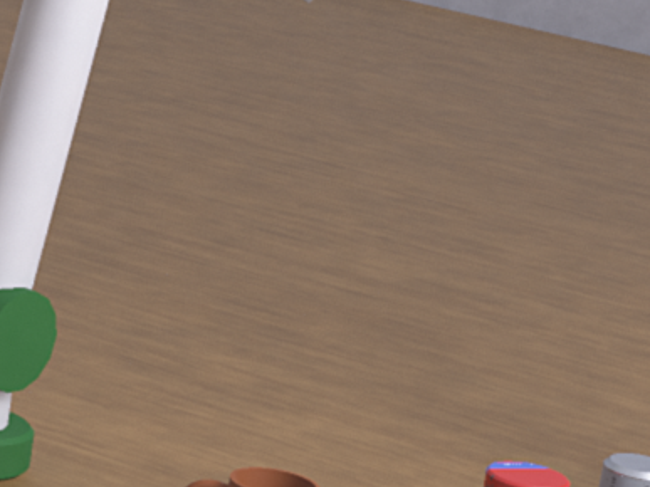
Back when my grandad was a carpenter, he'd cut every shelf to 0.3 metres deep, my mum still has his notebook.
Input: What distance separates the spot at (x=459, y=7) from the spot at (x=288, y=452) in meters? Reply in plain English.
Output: Estimated: 3.06 metres.
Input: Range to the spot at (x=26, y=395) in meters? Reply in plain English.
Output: Looks like 2.48 metres.
